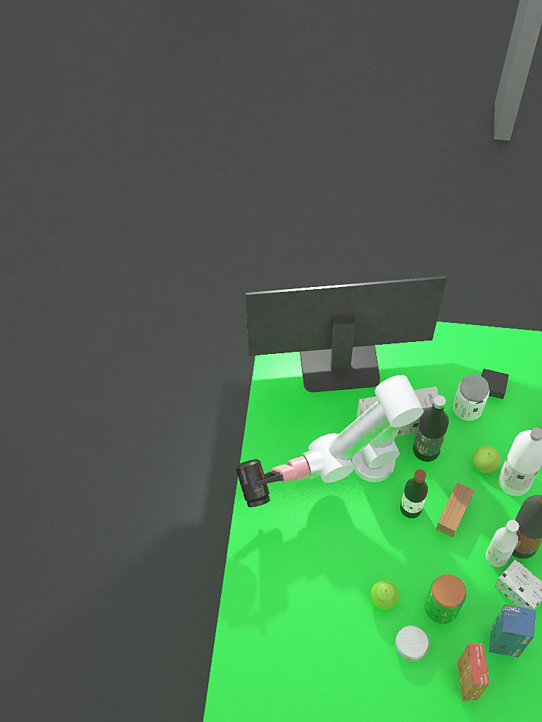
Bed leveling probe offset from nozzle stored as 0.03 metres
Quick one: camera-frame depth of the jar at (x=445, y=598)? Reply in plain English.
About 2.7 metres from the camera.

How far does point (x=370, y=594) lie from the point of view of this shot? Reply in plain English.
Roughly 2.8 metres.

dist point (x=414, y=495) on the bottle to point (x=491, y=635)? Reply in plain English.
I'd say 0.4 metres.

